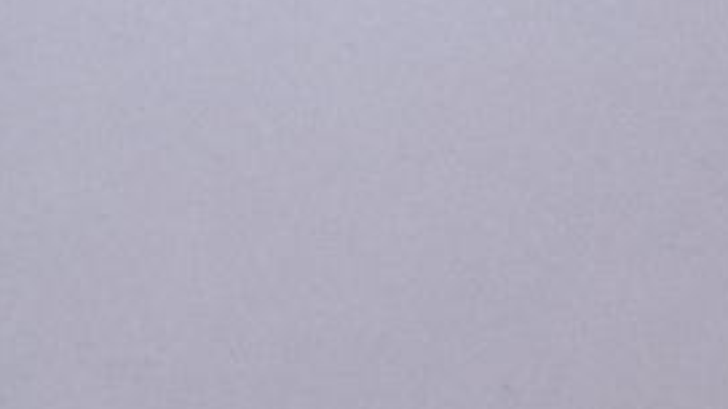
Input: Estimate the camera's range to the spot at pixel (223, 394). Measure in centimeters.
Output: Somewhere near 33.4 centimeters.
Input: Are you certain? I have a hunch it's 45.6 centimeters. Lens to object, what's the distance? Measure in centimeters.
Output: That's 33.4 centimeters.
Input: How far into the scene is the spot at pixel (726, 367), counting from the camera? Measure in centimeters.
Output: I'd estimate 32.7 centimeters.
